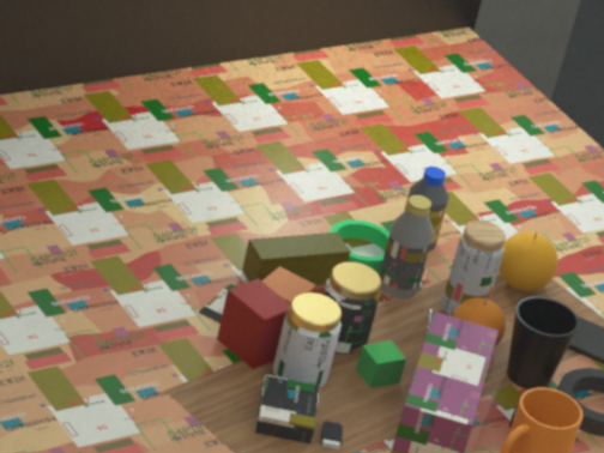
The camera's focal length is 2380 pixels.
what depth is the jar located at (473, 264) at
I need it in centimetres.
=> about 312 centimetres
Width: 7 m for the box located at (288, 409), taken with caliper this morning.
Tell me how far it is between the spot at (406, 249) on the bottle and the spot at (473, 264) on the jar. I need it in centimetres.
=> about 9 centimetres
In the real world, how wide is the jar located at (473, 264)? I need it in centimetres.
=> about 6 centimetres
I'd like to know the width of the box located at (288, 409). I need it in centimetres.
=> That 7 m doesn't fit this picture. I'd estimate 7 centimetres.
